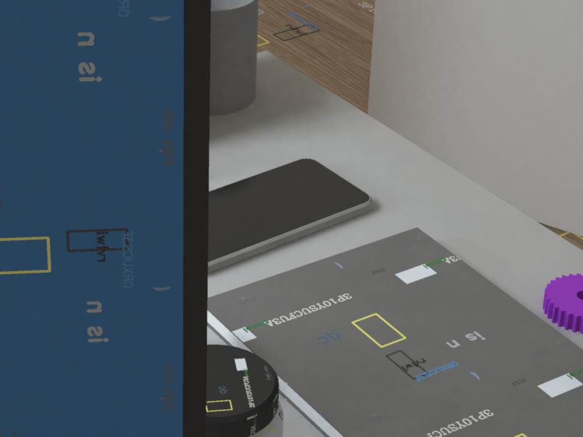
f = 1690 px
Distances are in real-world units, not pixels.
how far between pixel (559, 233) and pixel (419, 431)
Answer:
It's about 55.5 inches.
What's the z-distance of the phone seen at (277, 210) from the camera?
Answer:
Around 44 inches.
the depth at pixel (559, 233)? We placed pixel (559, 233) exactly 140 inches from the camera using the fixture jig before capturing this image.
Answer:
140 inches.
